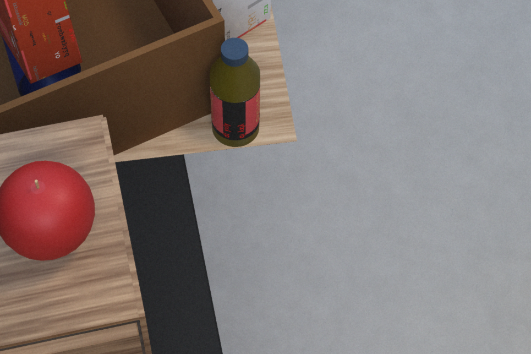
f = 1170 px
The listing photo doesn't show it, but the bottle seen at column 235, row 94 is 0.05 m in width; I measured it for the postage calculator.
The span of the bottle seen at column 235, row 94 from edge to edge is 0.05 m.
